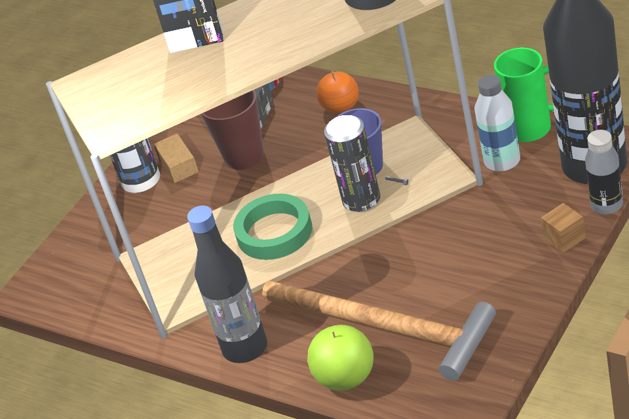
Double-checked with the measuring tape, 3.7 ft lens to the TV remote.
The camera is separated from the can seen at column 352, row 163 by 6.9 ft.
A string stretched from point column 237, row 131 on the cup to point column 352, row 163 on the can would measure 0.7 ft.
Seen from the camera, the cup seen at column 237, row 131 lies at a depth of 7.4 ft.
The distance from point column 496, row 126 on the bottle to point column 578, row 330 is 2.8 ft.
